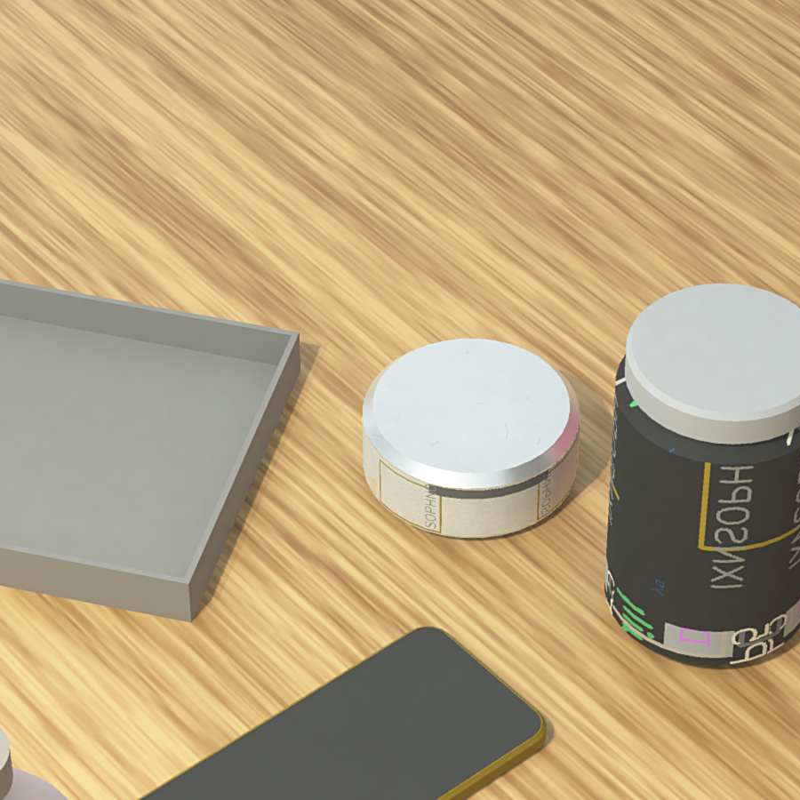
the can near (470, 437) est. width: 8.4 centimeters.
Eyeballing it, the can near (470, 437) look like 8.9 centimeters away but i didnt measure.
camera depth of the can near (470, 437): 126.4 centimeters.
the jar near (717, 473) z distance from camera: 115.2 centimeters.
